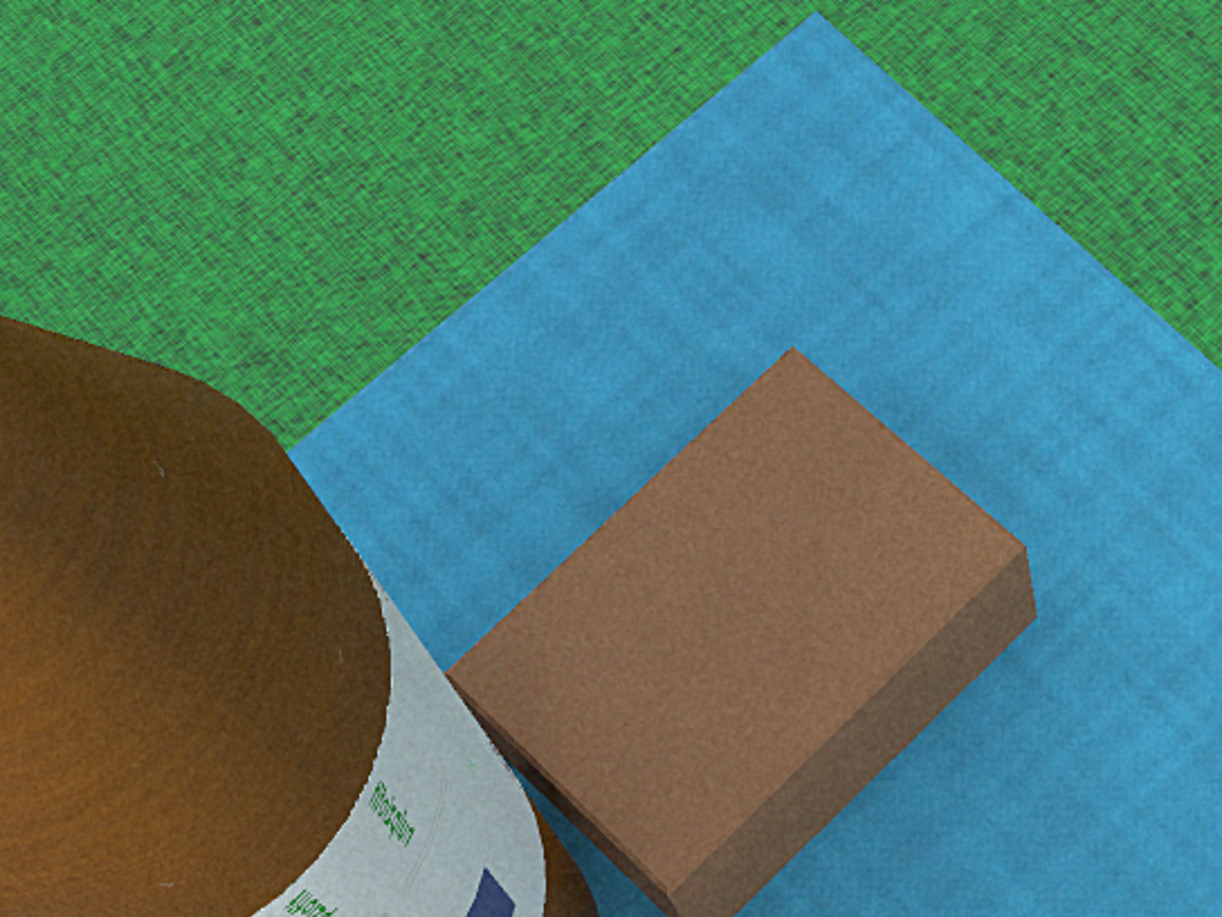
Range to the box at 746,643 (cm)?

39.8 centimetres

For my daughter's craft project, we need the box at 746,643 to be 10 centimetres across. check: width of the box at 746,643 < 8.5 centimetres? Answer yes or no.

Yes

